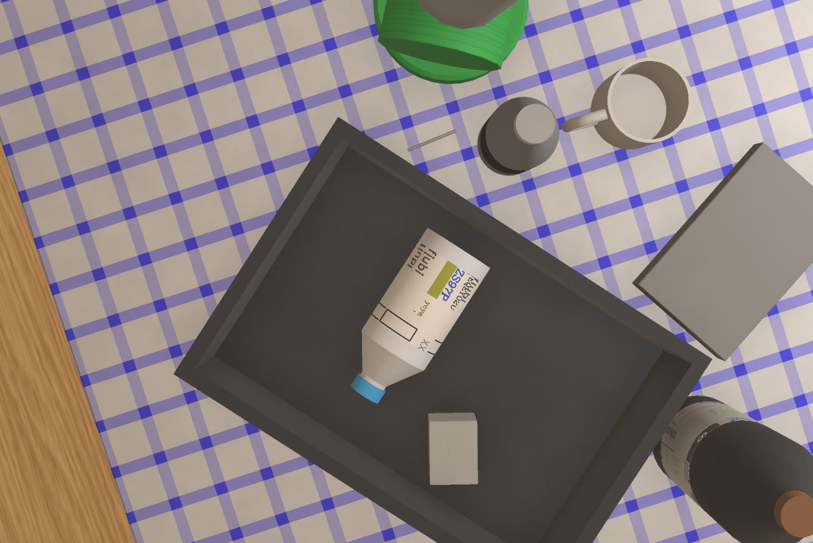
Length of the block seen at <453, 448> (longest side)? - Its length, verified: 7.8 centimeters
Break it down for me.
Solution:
Actual span = 7.8 cm (as stated)
Answer: 7.8 cm
